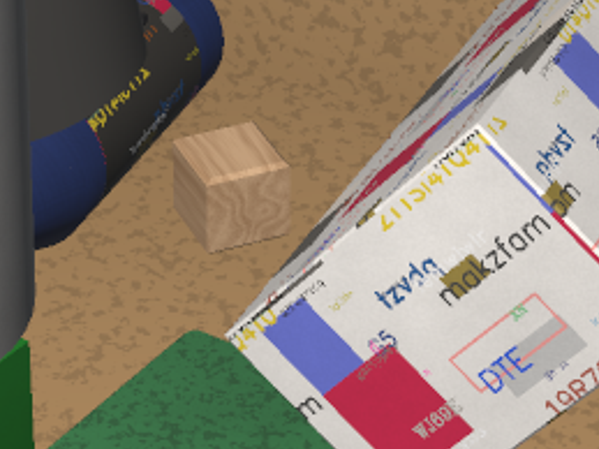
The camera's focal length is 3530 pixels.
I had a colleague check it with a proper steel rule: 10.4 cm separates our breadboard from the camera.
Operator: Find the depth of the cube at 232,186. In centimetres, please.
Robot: 94.4 cm
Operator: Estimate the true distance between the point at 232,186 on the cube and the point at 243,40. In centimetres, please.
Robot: 9.7 cm
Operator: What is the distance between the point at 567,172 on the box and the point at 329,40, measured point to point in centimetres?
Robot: 26.8 cm
